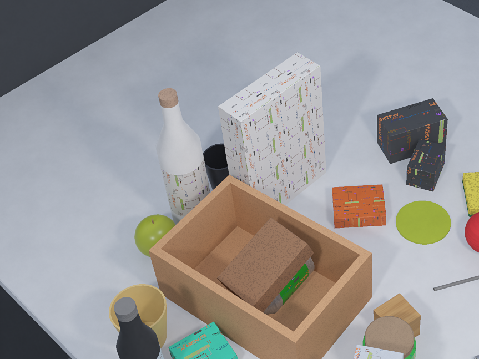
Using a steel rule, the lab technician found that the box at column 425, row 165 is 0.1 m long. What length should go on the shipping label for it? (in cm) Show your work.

Real span: about 10.0 cm (given)
So the length is 10.0 cm.
